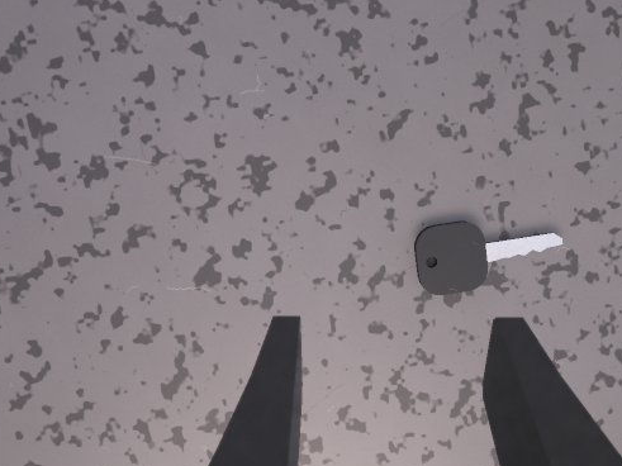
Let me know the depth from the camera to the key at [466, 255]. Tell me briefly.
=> Close to 22.5 cm.
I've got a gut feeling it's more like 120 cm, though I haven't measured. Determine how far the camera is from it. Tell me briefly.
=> That's 22.5 cm.
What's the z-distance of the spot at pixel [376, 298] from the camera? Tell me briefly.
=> That's 22.8 cm.
